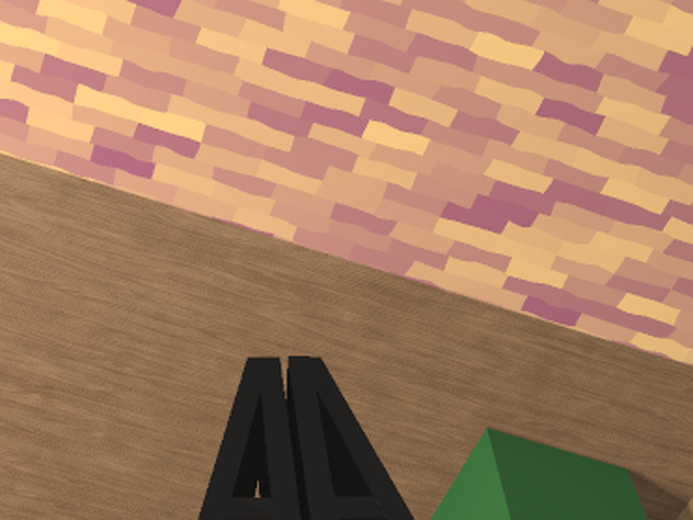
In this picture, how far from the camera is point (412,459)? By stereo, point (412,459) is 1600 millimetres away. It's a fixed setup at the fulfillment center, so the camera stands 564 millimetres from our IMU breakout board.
The camera is 1600 millimetres from point (412,459).

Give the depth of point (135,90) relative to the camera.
The depth is 445 millimetres.

